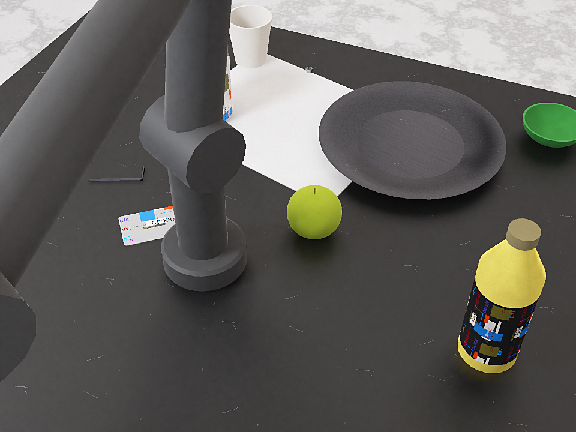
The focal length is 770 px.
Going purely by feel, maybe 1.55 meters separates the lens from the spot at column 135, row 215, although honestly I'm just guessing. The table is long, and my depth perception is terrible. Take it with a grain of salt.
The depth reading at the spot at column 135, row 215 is 1.01 meters.
